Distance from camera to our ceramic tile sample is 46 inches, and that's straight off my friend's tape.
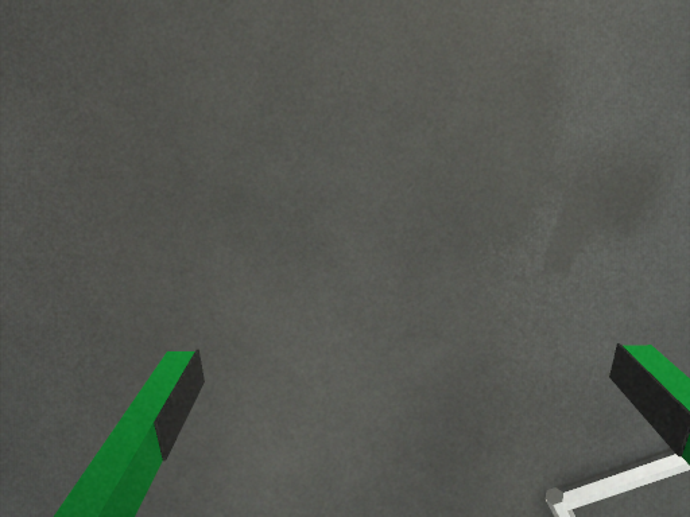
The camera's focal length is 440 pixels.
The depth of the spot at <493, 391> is 7.2 inches.
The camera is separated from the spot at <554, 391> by 7.1 inches.
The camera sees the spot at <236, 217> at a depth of 6.1 inches.
